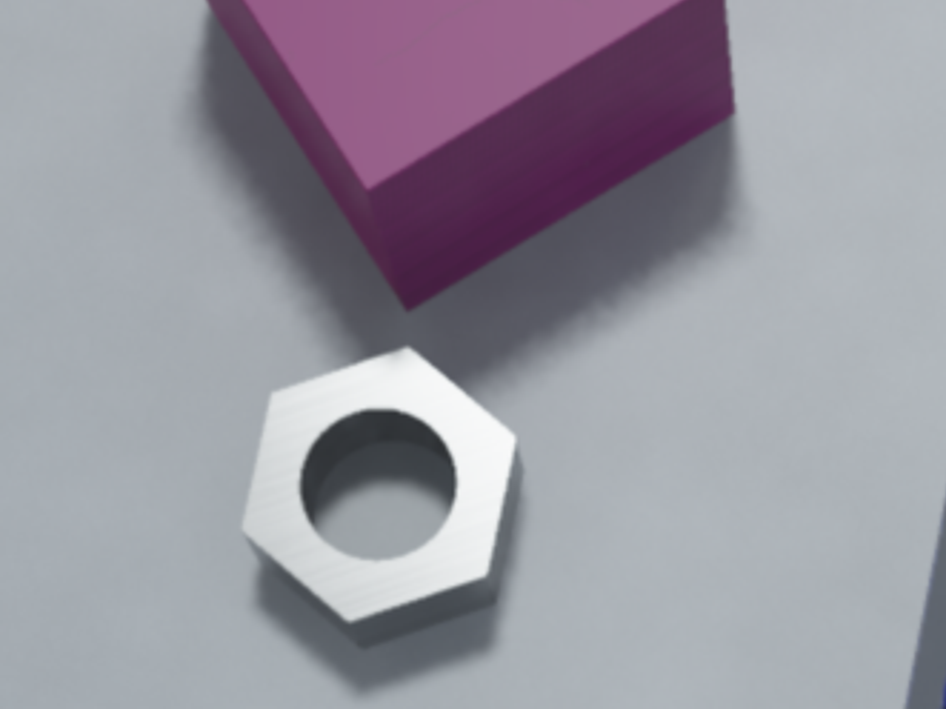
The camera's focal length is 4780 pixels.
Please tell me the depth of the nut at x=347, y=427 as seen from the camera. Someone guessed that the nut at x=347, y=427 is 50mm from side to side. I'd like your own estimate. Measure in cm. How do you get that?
Physical size: about 4.3 cm
Opposite edges: (251, 544), (519, 453)
Size in the image = sqrt((519 - 251)^2 + (544 - 453)^2) = 283 px
Depth = focal length * physical size / size in the image = 4780 * 4.3 / 283 = 72.6 cm
